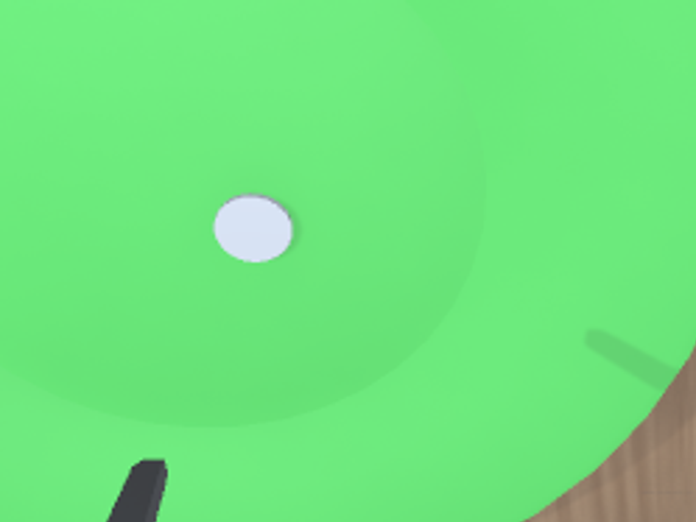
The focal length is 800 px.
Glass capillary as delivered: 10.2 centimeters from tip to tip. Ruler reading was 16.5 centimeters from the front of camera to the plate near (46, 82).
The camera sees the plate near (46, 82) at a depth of 16.5 centimeters.
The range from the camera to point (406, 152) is 17.2 centimeters.
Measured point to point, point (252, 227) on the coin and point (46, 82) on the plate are 5.2 centimeters apart.
